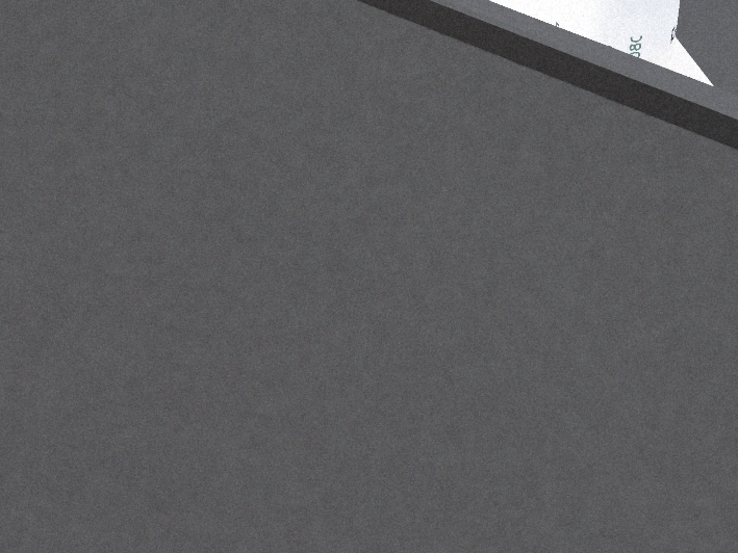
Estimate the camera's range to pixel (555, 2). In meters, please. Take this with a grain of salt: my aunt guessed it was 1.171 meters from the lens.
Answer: 1.485
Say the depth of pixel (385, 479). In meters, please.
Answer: 0.773
